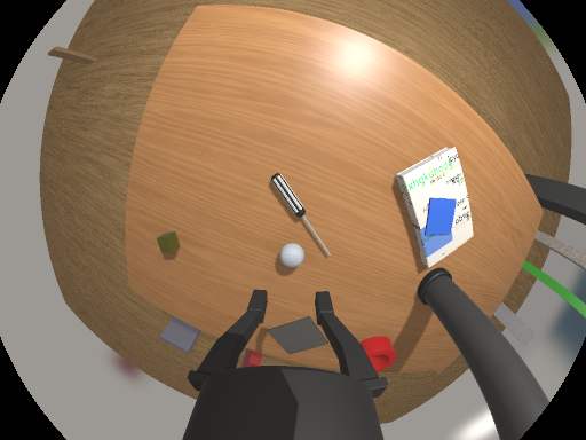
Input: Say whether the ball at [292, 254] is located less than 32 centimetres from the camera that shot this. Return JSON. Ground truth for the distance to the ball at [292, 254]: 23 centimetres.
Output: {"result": true}
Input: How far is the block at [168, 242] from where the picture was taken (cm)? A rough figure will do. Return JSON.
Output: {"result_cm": 24}
